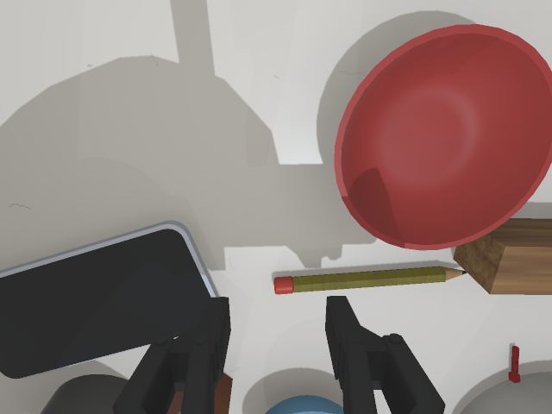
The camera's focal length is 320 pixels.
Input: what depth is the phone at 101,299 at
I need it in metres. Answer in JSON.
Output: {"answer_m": 0.184}
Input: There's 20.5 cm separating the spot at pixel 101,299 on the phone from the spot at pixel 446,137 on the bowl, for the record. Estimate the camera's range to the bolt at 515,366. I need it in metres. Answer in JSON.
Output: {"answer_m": 0.212}
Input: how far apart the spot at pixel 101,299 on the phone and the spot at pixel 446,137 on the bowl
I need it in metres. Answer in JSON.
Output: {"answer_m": 0.205}
